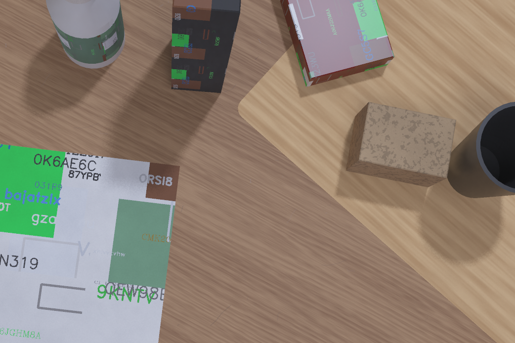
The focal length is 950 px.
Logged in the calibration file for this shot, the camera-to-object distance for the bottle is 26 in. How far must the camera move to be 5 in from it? 21 in
